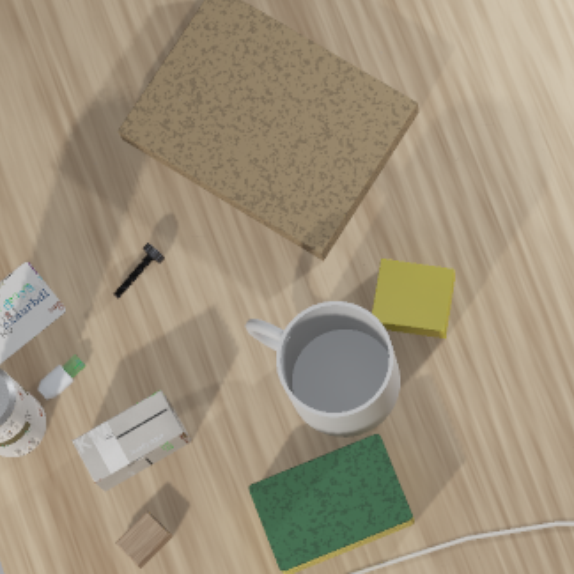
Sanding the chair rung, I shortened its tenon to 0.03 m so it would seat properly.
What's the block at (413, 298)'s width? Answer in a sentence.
That'd be about 0.06 m.
